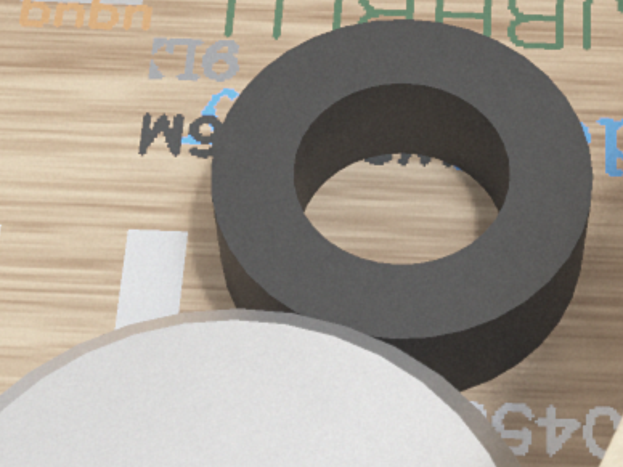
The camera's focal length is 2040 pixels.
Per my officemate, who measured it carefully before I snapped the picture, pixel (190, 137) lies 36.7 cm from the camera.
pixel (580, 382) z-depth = 33.8 cm
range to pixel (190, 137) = 36.7 cm
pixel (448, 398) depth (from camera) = 29.5 cm
